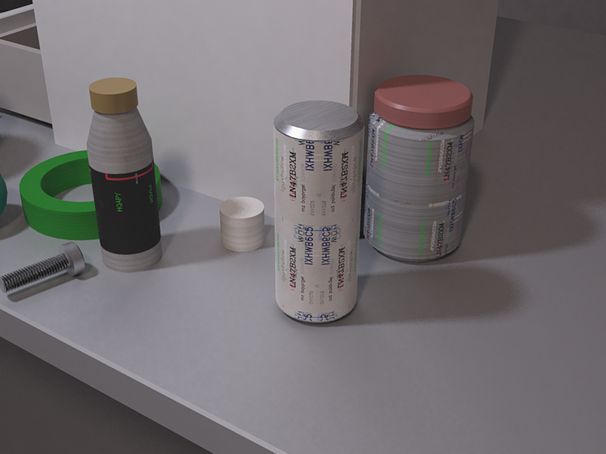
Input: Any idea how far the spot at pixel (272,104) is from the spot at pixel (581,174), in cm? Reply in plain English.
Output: About 28.8 cm.
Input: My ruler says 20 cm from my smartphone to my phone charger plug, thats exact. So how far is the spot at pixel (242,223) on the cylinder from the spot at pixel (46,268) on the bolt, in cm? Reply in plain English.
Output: My estimate is 13.7 cm.
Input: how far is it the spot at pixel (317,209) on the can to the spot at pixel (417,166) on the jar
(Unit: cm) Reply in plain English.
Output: It's about 9.9 cm.
